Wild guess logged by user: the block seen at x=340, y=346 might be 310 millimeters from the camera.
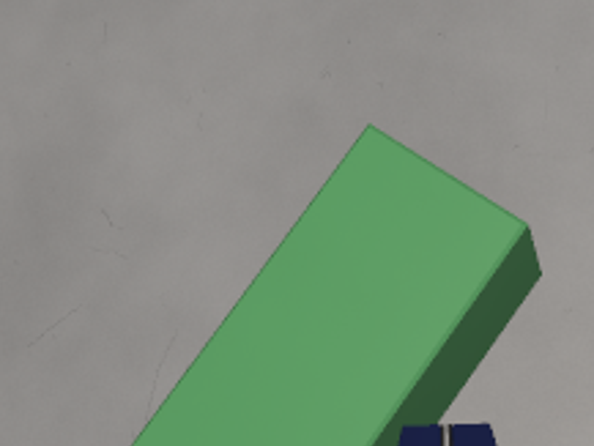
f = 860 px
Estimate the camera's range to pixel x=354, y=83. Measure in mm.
232 millimeters
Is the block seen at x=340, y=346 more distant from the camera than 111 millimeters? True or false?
true
